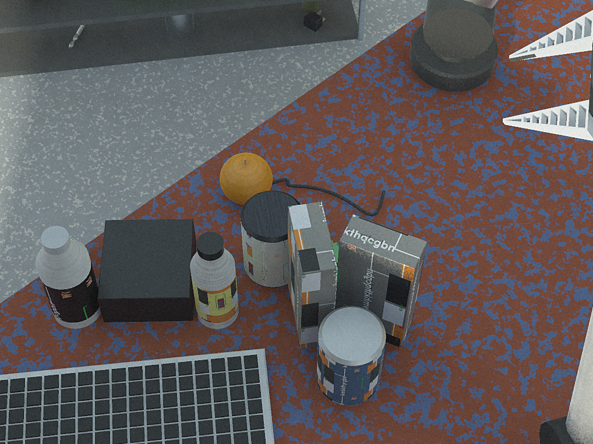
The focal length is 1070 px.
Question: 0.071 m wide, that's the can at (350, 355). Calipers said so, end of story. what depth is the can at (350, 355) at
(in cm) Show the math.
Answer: Physical size = 7.1 cm (your figure)
Opposite edges: (317, 354), (383, 357)
Size in pixels = √((383 − 317)² + (357 − 354)²) = 66 px
Depth = focal length × physical size / size in pixels = 1070 × 7.1 / 66 = 115.1 cm
